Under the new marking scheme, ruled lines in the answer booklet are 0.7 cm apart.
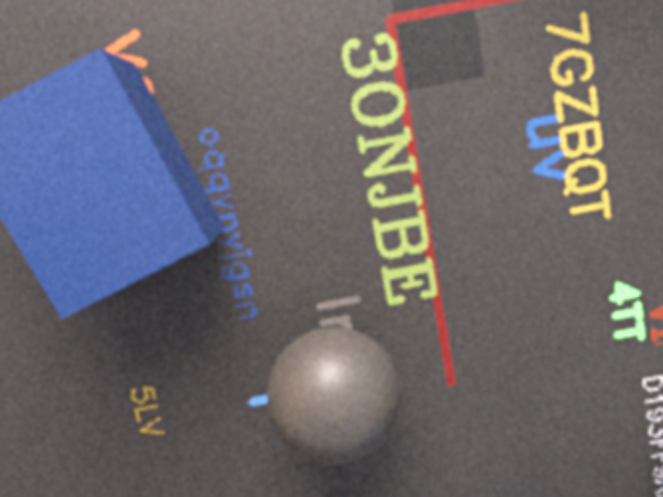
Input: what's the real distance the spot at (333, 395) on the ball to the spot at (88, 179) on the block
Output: 8.5 cm
